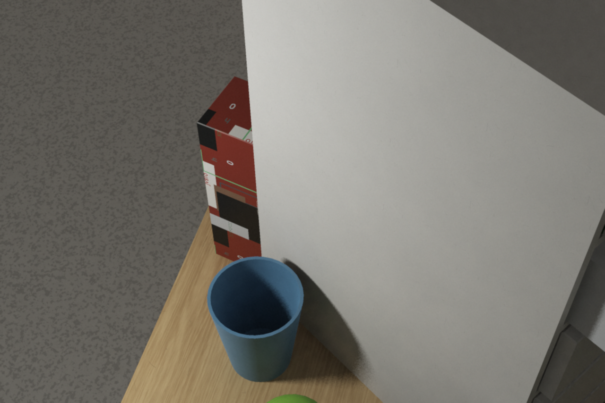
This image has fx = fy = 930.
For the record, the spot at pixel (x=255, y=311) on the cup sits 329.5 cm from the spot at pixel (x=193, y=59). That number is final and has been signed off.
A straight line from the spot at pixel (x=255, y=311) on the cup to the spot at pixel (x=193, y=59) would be 329.5 cm long.
